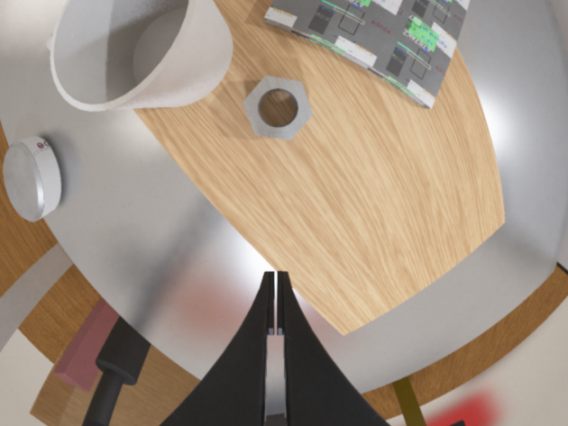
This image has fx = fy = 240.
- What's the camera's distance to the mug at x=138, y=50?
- about 4.9 in
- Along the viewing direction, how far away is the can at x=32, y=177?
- about 4.9 in
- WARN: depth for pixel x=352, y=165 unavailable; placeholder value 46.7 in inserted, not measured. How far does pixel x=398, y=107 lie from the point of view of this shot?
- about 6.1 in
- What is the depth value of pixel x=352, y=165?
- about 6.8 in
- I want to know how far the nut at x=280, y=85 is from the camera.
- about 5.1 in
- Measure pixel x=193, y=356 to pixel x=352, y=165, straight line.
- about 12.3 in
